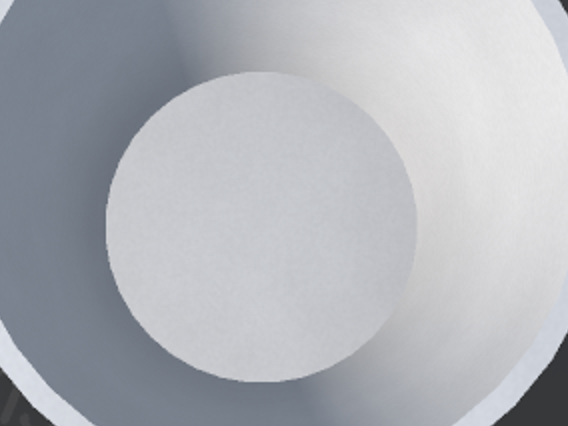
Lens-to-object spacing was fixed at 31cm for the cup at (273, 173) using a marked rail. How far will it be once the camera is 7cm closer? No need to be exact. 24cm
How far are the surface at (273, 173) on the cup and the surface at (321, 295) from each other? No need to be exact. around 2cm
